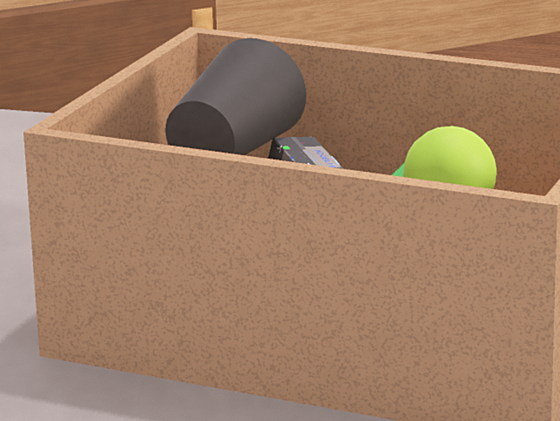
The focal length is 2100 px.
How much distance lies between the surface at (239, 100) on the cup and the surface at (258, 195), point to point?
0.12 meters.

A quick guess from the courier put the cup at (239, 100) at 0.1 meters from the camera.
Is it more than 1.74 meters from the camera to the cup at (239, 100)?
No.

